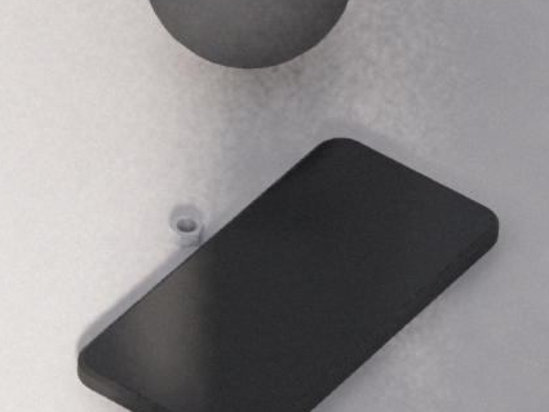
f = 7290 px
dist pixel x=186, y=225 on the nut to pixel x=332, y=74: 0.09 metres
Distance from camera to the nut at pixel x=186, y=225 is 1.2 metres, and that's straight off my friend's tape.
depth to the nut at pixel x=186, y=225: 1.2 metres
